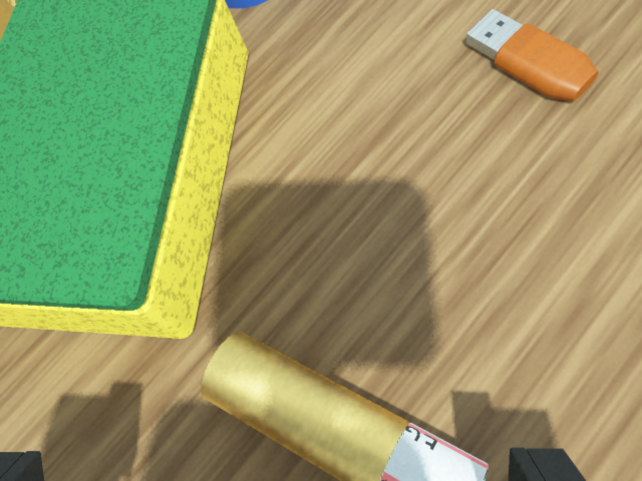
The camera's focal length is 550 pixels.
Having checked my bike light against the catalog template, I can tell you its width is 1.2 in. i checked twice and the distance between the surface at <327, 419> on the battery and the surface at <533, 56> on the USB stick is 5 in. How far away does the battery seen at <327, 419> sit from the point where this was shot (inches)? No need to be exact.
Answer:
Depth: 5 in.
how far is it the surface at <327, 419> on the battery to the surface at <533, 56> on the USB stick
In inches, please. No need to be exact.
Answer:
Straight line: 5 in.
